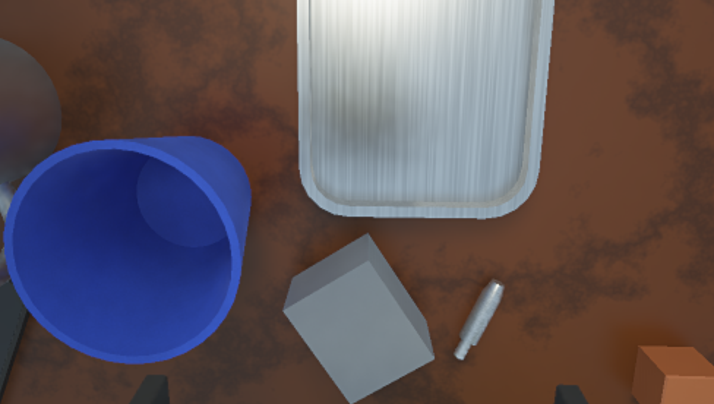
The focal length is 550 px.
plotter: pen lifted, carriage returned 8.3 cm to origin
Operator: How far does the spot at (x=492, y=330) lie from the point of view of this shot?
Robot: 28.4 cm
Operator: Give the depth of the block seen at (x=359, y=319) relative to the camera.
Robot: 24.4 cm
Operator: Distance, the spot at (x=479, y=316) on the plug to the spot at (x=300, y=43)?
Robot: 15.3 cm
